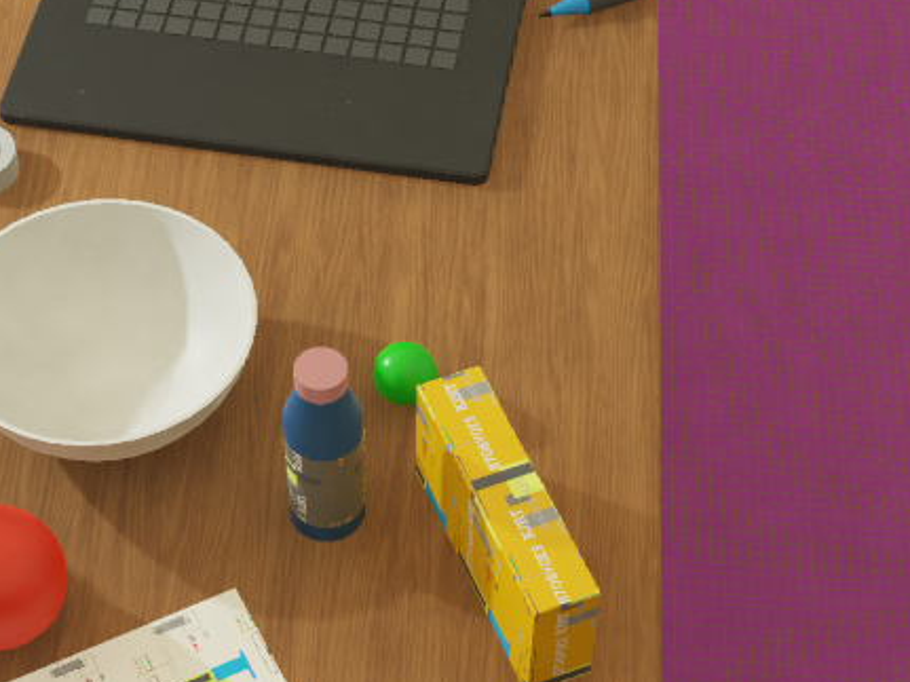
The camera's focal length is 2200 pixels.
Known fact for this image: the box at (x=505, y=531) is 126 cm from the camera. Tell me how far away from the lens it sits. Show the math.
Depth ≈ 126.0 cm (as stated)
So the depth is 126.0 cm.
